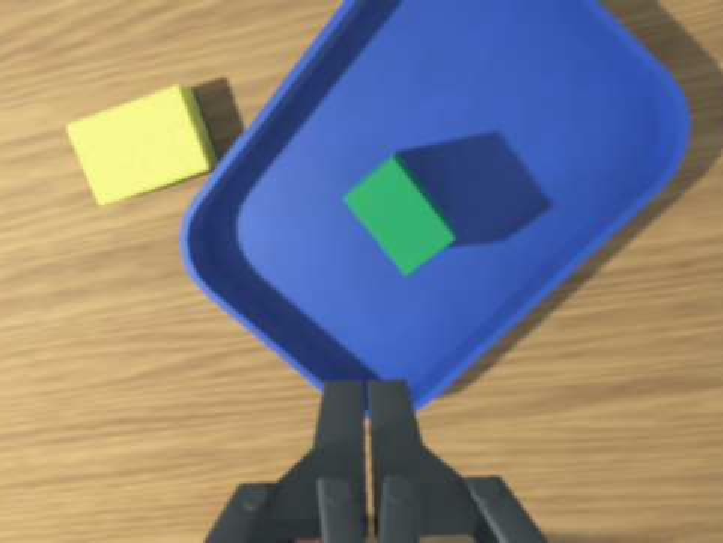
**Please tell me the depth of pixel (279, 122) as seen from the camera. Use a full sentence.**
Measured from the camera, pixel (279, 122) is 0.368 meters away.

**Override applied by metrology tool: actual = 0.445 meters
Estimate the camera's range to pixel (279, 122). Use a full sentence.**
In camera coordinates, pixel (279, 122) has a depth of 0.445 meters.

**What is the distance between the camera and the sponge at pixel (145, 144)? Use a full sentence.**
Measured from the camera, the sponge at pixel (145, 144) is 0.431 meters away.

